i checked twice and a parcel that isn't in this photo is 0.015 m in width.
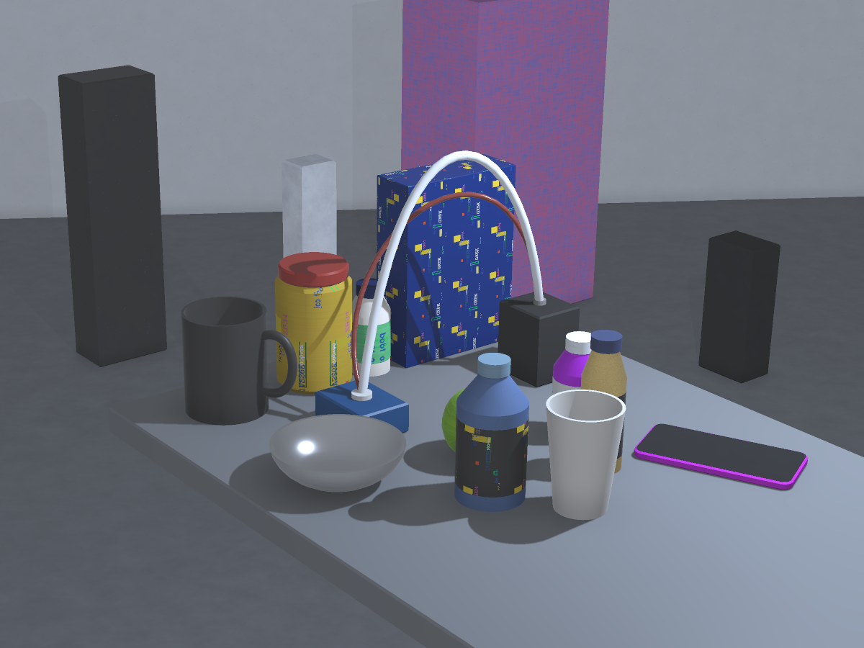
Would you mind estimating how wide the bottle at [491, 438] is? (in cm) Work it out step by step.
Depth ≈ 148.9 cm
Endpoints: (456, 431), (527, 433)
Apparent size = √((527 - 456)² + (433 - 431)²) = 71 px
Focal length ≈ 1630 px
Physical size = depth × apparent size / focal length = 148.9 × 71 / 1630 = 6.5 cm
